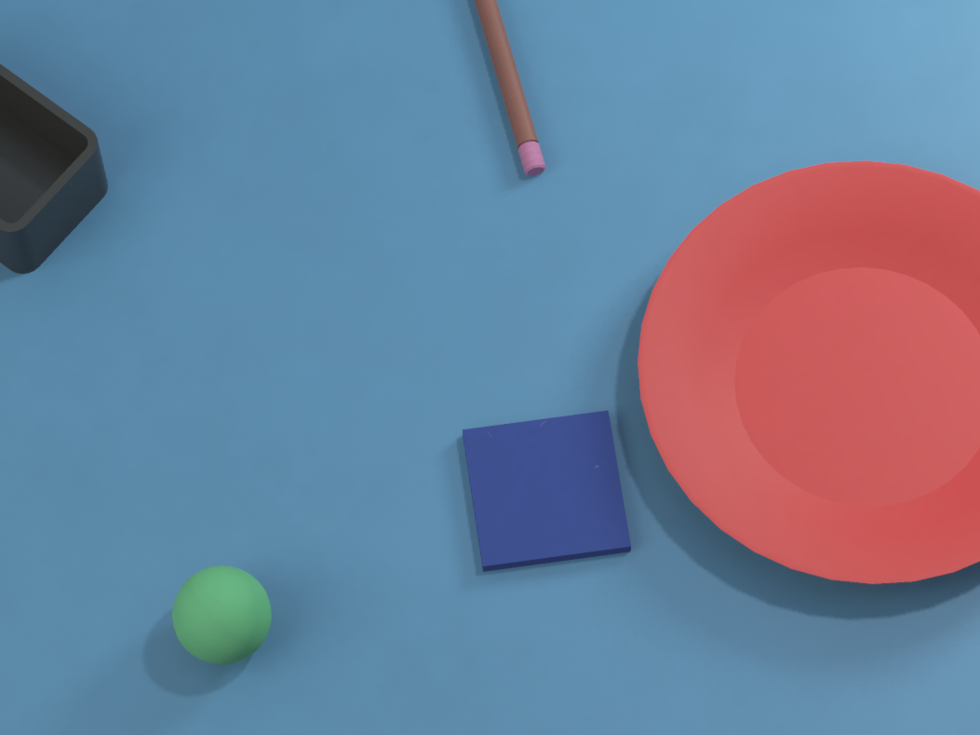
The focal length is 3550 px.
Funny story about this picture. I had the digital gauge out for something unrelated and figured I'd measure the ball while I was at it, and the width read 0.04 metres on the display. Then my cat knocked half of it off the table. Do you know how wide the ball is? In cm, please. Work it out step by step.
True size = 4.0 cm (your figure)
So the width is 4.0 cm.
